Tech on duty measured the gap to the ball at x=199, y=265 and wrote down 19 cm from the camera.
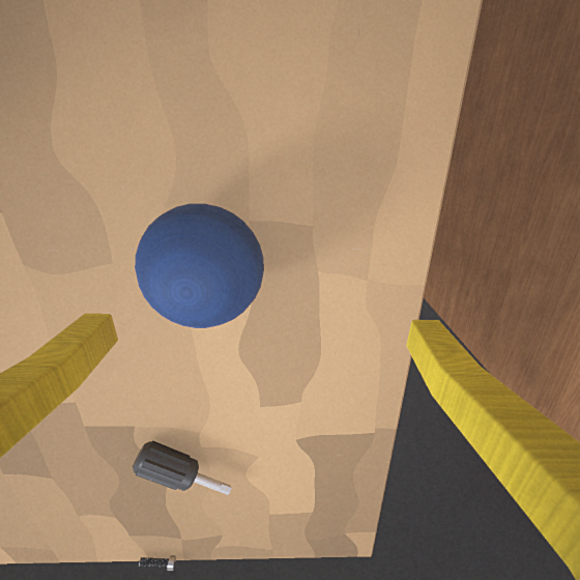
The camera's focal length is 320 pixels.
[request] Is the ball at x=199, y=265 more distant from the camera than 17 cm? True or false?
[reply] true
